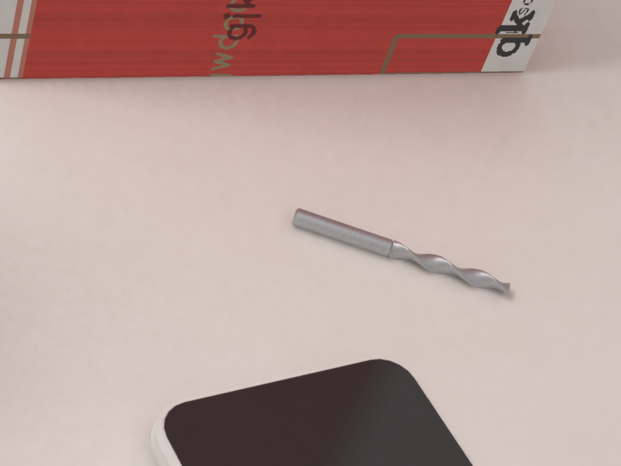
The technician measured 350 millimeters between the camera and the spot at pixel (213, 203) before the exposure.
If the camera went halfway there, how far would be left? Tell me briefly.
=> That comes to 175 millimeters.
